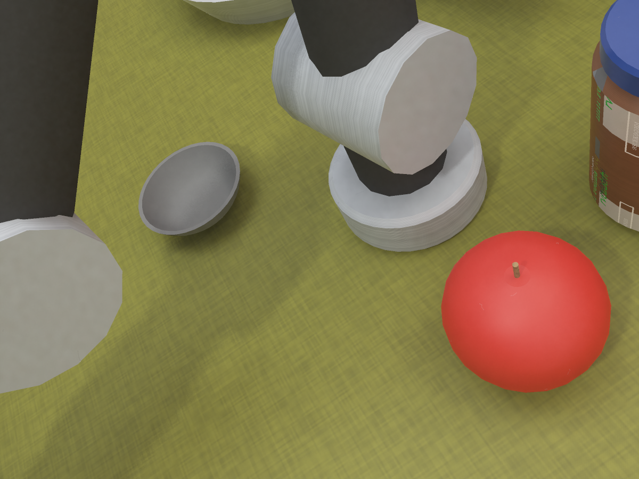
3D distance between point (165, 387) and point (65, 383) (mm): 80
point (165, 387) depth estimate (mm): 389
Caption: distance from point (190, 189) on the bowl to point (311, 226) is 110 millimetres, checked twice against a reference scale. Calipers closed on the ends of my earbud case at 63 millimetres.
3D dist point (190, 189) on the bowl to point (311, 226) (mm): 110
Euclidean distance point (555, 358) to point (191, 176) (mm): 303
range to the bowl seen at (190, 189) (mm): 466
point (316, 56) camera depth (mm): 290
